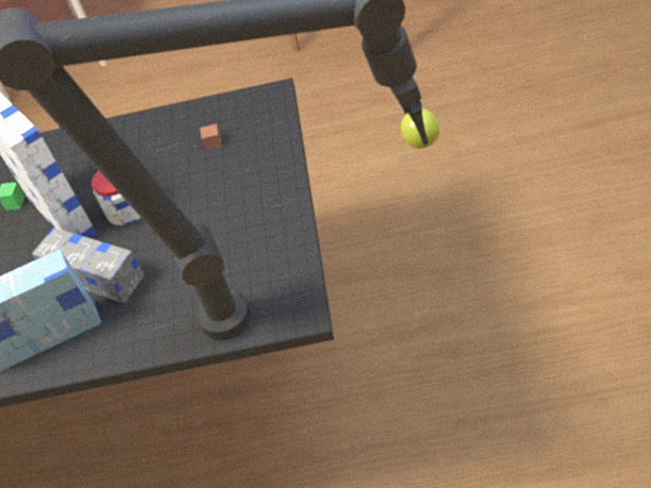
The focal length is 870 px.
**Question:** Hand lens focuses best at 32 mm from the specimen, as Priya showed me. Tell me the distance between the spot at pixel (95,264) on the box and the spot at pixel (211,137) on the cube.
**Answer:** The segment joining the spot at pixel (95,264) on the box and the spot at pixel (211,137) on the cube has a length of 400 mm.

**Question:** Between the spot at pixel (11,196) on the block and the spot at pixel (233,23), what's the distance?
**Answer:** A string stretched from the spot at pixel (11,196) on the block to the spot at pixel (233,23) would measure 911 mm.

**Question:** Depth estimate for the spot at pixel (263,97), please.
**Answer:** The range from the camera to the spot at pixel (263,97) is 1955 mm.

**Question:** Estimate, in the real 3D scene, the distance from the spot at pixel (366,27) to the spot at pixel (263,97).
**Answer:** A straight line from the spot at pixel (366,27) to the spot at pixel (263,97) would be 811 mm long.

